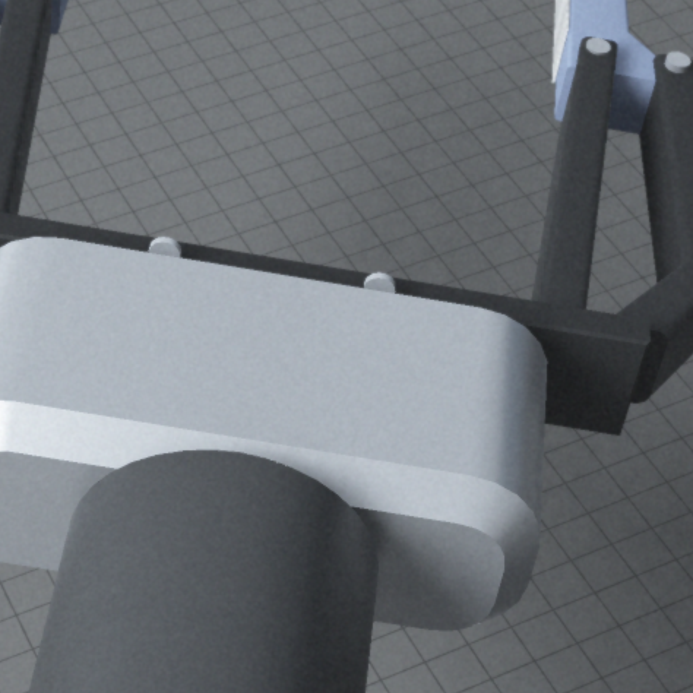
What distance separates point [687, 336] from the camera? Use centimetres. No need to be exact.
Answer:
38
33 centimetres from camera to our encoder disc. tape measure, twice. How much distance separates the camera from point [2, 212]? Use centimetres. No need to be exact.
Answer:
36
